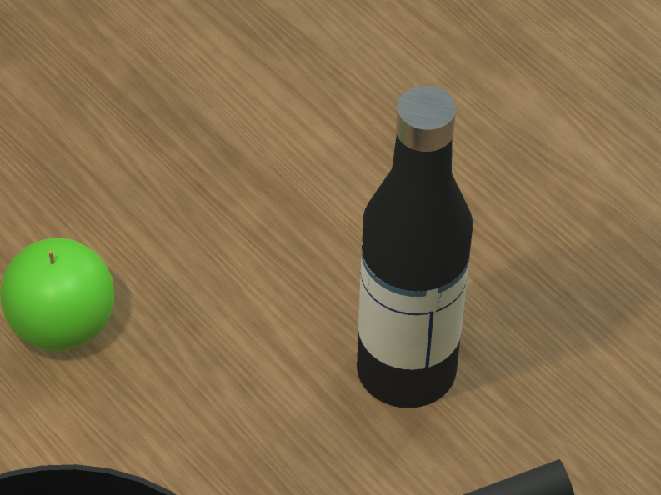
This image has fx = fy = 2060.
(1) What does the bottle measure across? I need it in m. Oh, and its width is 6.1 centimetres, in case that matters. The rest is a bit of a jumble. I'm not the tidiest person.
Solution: 0.061 m wide.
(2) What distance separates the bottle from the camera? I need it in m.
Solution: The camera is 1.147 m from the bottle.
